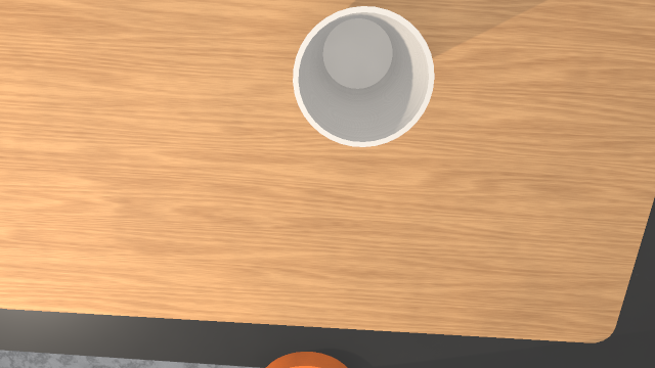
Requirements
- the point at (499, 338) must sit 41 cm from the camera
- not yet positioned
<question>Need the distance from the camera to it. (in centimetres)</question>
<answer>Approximately 47.3 cm</answer>
